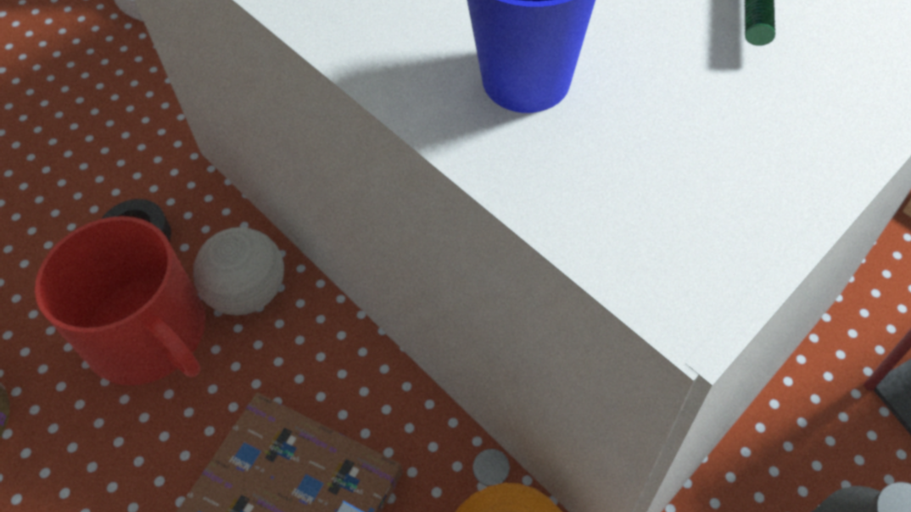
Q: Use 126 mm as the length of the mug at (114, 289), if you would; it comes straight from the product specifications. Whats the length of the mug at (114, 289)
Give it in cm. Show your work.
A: Actual size ≈ 12.6 cm (from the question)
Answer: 12.6 cm
